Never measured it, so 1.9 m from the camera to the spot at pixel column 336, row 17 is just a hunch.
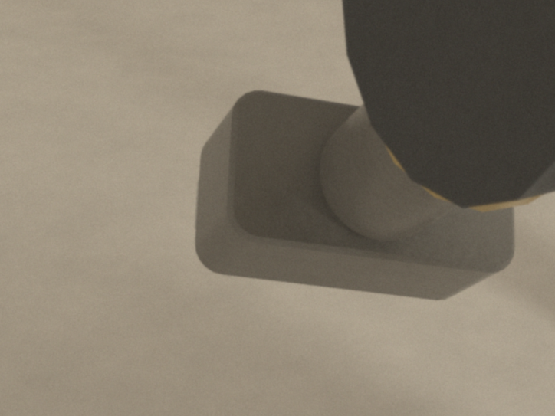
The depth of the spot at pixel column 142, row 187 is 0.97 m.
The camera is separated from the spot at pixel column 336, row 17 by 1.46 m.
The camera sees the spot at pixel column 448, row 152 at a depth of 0.29 m.
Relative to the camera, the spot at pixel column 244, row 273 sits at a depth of 0.45 m.
